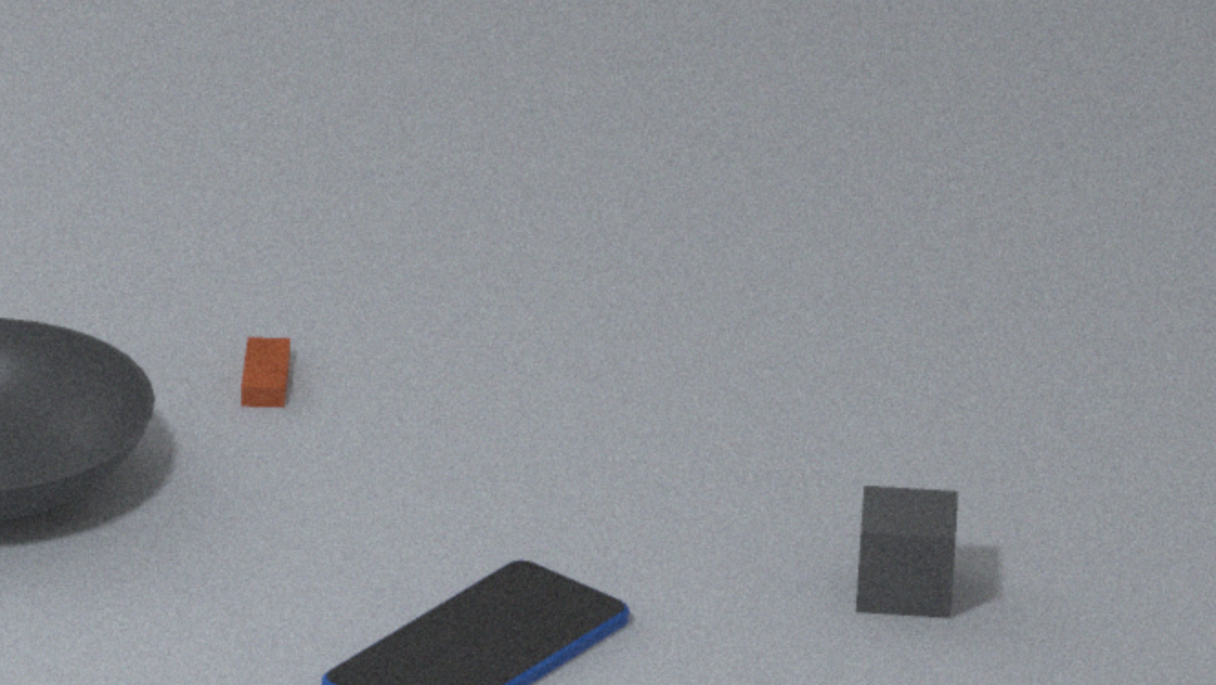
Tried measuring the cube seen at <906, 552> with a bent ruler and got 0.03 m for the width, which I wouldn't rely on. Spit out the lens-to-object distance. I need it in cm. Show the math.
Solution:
True size ~ 4.1 cm
Opposite edges: (861, 548), (954, 554)
Apparent size = sqrt((954 - 861)**2 + (554 - 548)**2) = 93 px
Focal length ~ 5630 px
Depth = focal length * true size / apparent size = 5630 * 4.1 / 93 = 248.2 cm
